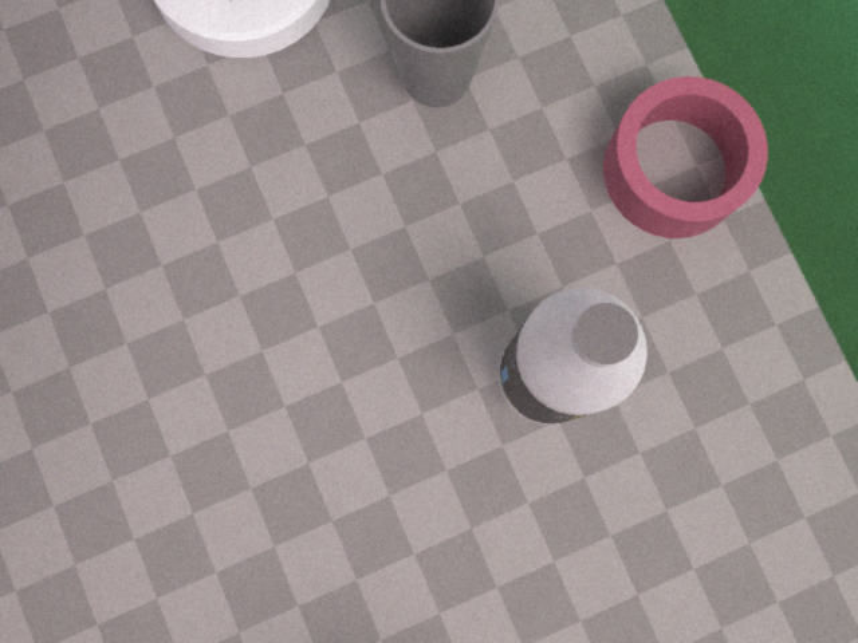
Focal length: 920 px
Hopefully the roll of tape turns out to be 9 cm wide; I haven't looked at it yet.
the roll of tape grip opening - 11 cm
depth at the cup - 66 cm
